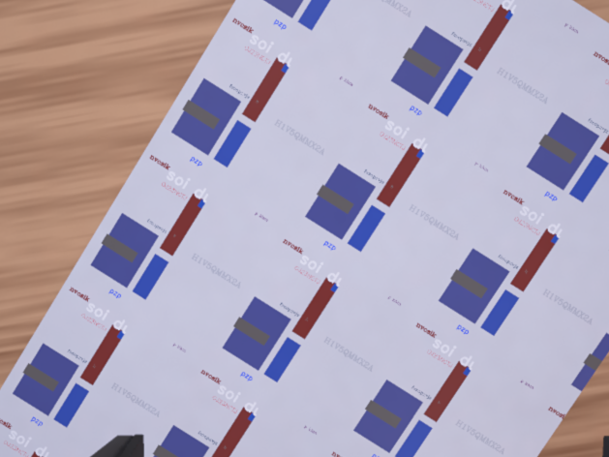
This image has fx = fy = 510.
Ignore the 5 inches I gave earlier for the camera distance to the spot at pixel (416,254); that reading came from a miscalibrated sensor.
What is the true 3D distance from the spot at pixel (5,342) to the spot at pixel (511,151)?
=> About 9 inches apart.
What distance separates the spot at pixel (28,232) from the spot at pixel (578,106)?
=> I'd say 9 inches.
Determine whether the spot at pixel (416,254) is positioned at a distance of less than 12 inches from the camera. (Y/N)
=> Y
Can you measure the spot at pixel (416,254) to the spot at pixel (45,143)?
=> 6 inches or so.
